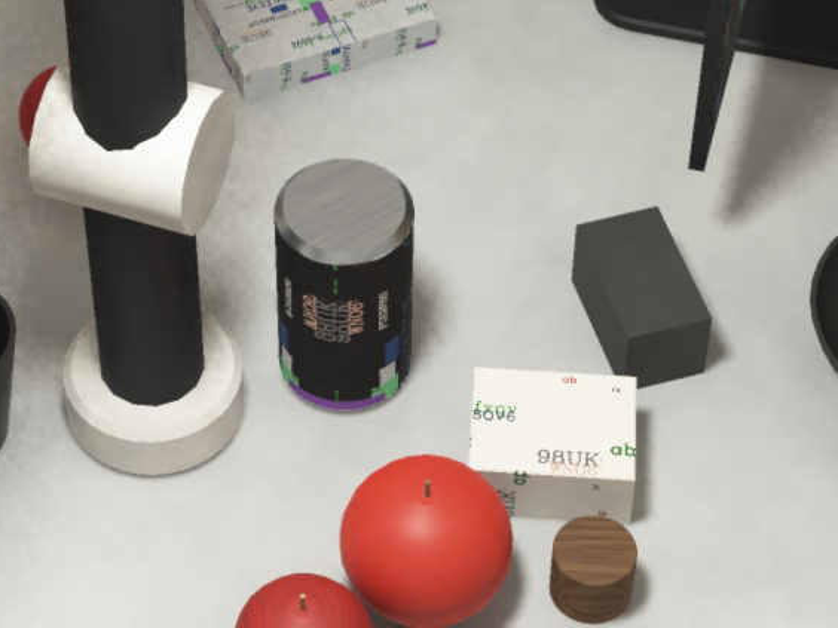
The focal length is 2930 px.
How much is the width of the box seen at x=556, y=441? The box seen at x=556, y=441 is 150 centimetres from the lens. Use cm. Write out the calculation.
Distance from the camera = 150.0 cm (given)
Edge pixels: (469, 440), (635, 450)
Size in the image = sqrt((635 - 469)^2 + (450 - 440)^2) = 166 px
True size = distance from the camera * size in the image / focal length = 150.0 * 166 / 2930 = 8.5 cm
